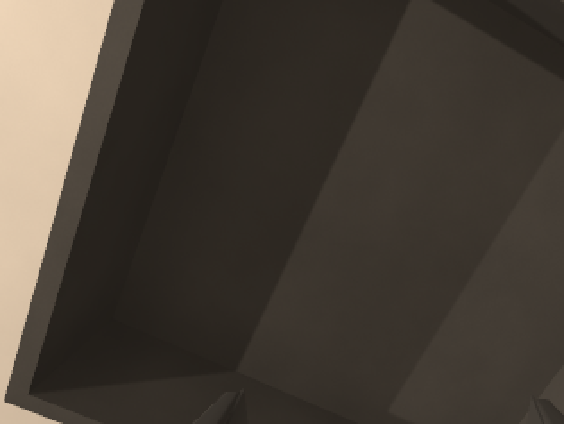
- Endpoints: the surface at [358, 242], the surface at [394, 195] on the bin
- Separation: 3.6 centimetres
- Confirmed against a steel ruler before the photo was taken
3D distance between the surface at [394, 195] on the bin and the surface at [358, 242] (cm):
3.6
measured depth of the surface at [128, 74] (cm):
24.4
